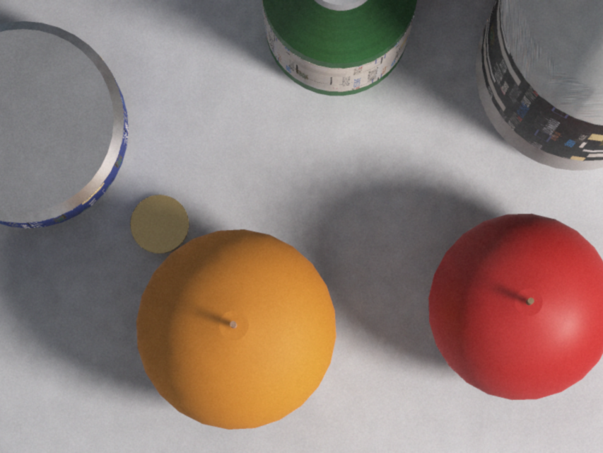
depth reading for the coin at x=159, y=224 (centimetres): 112.9
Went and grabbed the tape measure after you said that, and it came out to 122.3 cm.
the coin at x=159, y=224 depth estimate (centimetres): 122.3
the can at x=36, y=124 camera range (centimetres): 119.1
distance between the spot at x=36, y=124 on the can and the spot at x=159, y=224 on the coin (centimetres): 7.7
